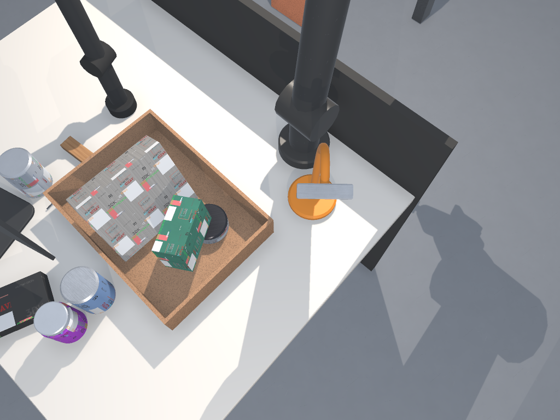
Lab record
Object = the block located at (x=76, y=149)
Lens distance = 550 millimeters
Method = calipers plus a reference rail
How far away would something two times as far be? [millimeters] 1100 millimeters.
